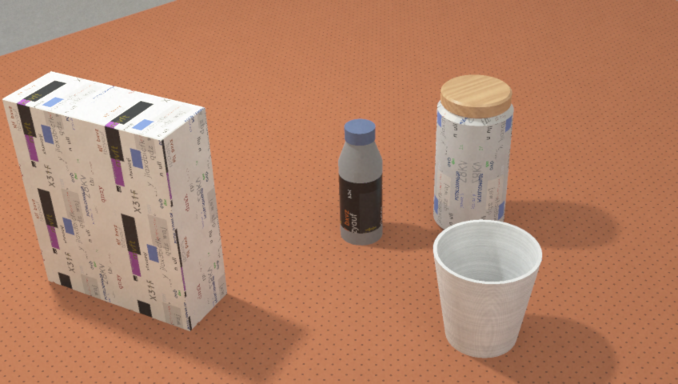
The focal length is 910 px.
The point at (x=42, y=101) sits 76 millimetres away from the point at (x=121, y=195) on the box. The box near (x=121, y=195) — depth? Roughly 555 millimetres
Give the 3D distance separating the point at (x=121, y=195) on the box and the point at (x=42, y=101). 76 millimetres
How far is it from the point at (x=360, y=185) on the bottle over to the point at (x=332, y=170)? Roughly 120 millimetres
